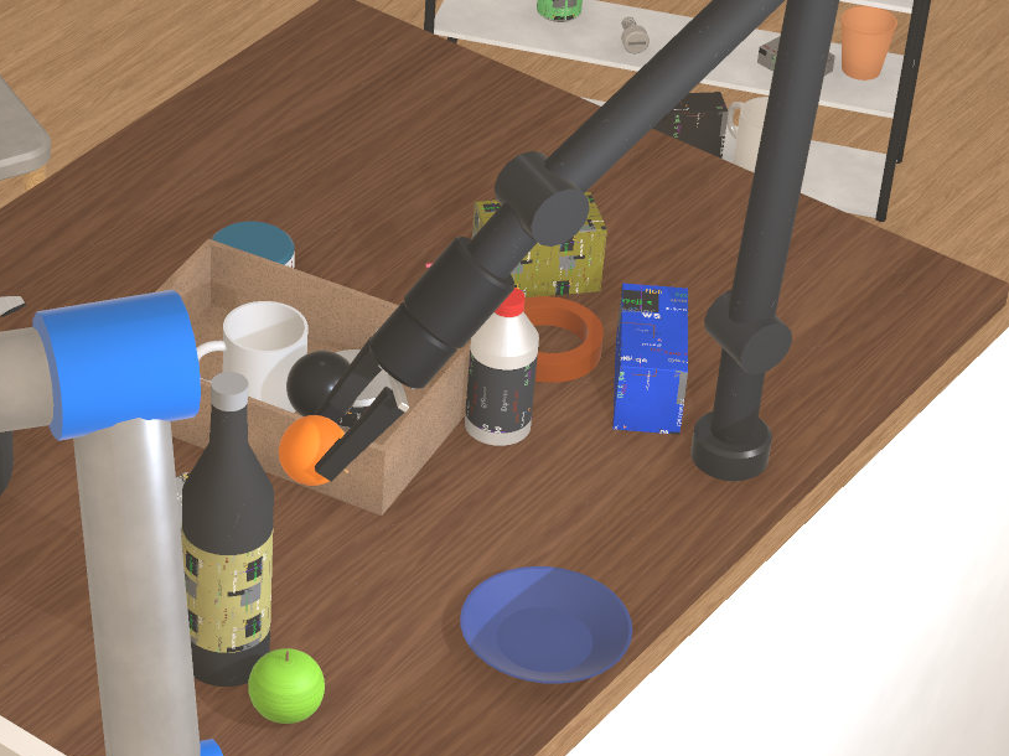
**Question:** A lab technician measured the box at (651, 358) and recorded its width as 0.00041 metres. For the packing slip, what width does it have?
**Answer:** 0.00041 metres can't be right. It looks like about 0.07 metres.

